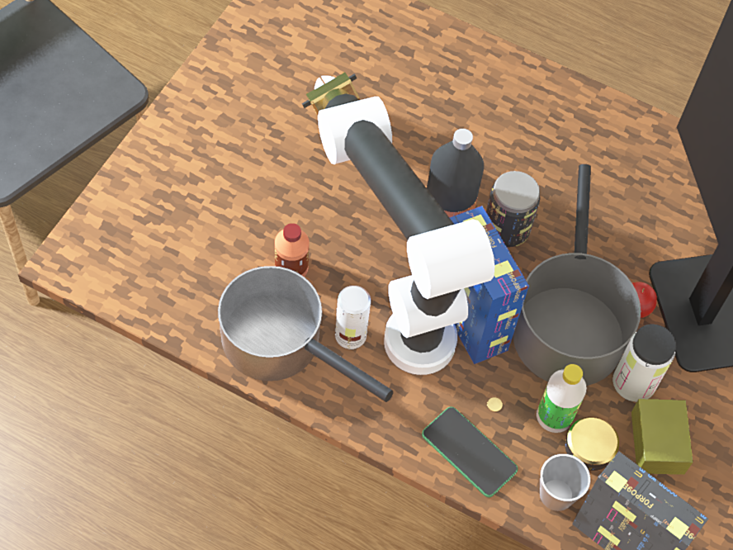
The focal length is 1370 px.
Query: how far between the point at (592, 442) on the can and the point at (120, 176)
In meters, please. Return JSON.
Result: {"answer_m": 0.96}
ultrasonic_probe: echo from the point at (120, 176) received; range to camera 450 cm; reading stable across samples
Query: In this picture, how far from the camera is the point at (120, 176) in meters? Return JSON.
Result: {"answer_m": 4.5}
